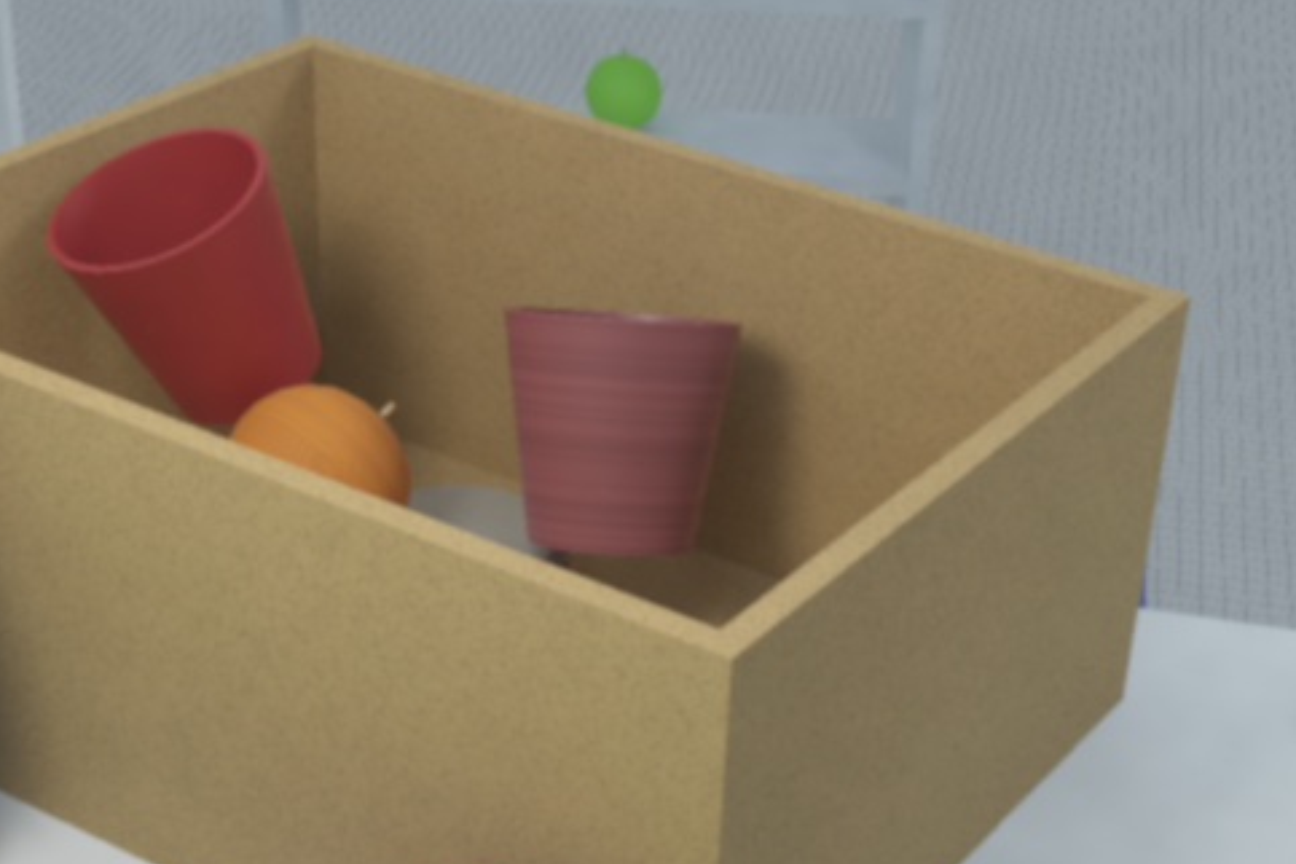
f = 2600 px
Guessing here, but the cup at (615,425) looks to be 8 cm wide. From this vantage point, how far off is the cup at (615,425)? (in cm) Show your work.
Actual size ≈ 7.3 cm
Endpoints: (517, 427), (715, 439)
Apparent size = √((715 − 517)² + (439 − 427)²) = 198 px
Depth = focal length × actual size / apparent size = 2600 × 7.3 / 198 = 95.9 cm
